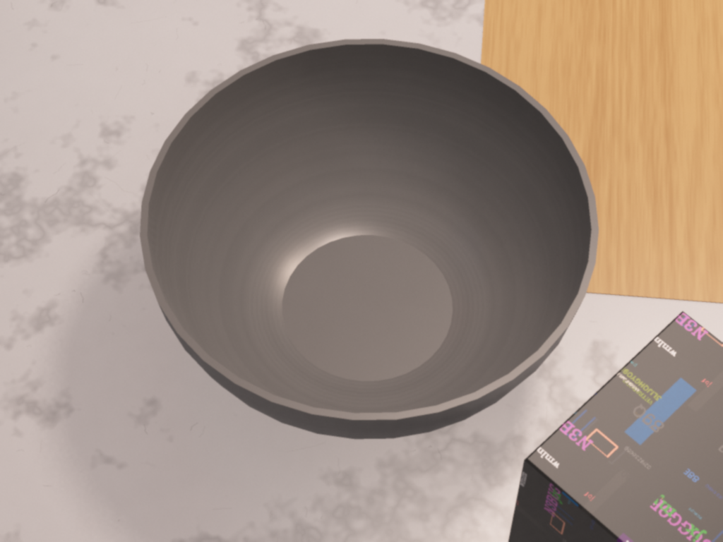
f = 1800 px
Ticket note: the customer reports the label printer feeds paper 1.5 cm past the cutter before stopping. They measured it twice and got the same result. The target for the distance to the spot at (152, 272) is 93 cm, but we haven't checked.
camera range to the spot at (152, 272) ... 71.9 cm.
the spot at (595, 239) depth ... 73 cm.
